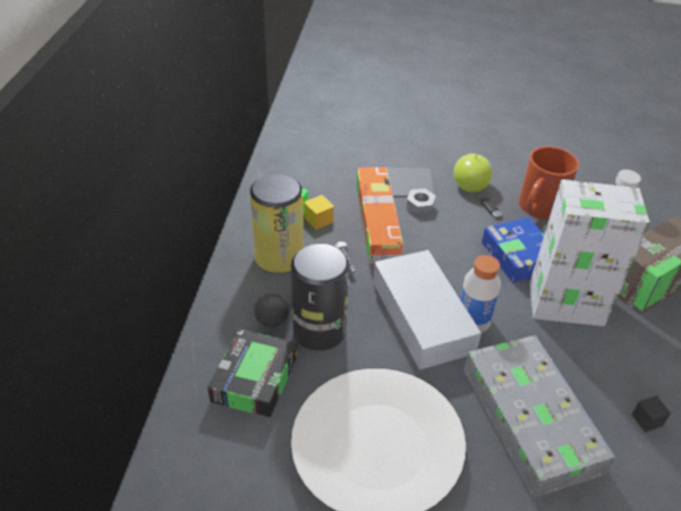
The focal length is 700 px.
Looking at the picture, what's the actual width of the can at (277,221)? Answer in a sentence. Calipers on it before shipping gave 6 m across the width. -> About 6 centimetres, going by the photo. Is 6 m a typo?
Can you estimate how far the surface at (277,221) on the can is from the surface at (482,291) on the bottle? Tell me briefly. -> Estimated: 27 centimetres.
